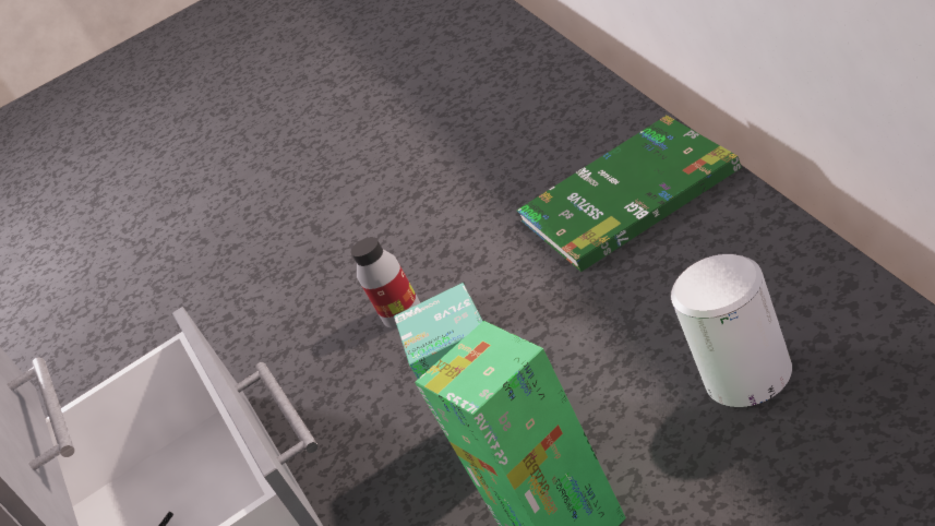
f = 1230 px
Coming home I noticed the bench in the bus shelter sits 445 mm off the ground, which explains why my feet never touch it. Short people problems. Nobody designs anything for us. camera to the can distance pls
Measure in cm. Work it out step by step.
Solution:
Real size ≈ 7.1 cm
Edges: (690, 345), (776, 316)
Size in the image = √((776 − 690)² + (345 − 316)²) = 91 px
Depth = focal length × real size ÷ size in the image = 1230 × 7.1 ÷ 91 = 96.0 cm
